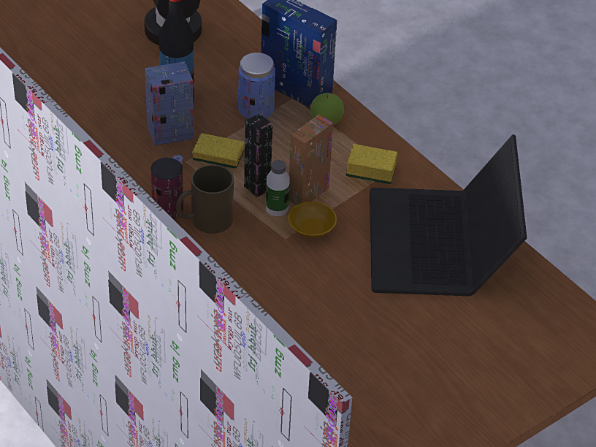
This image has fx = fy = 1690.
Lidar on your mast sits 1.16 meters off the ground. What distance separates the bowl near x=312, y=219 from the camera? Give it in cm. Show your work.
True size ≈ 10.1 cm
Endpoints: (288, 219), (336, 219)
Size in the image = 336 - 288 = 48 px
Distance = focal length * true size / size in the image = 1690 * 10.1 / 48 = 355.6 cm
